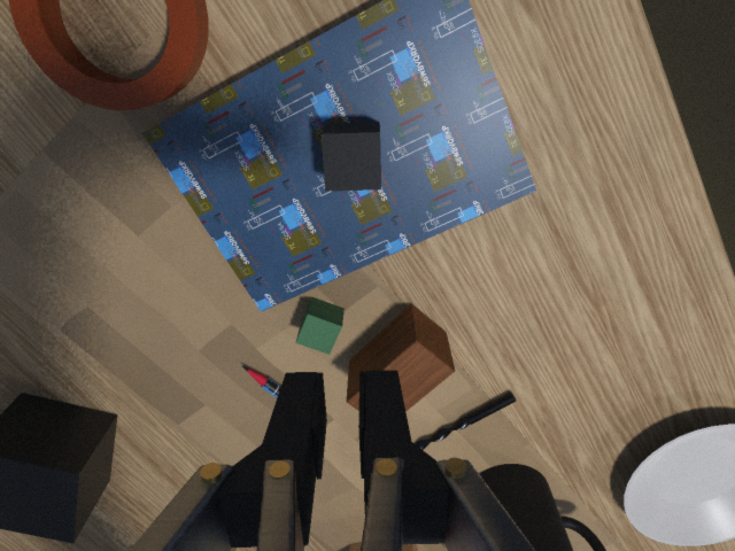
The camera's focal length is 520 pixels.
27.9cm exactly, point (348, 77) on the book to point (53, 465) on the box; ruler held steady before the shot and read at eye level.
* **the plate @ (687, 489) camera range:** 37.6cm
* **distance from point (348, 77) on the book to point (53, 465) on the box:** 27.9cm
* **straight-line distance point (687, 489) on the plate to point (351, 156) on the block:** 34.6cm
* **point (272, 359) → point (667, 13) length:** 44.7cm
